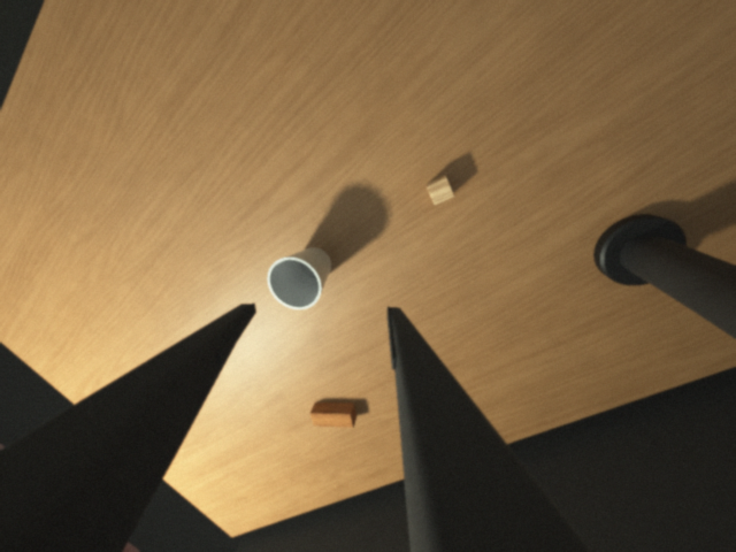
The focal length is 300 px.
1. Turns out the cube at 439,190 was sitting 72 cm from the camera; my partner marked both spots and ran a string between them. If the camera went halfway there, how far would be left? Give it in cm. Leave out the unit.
36
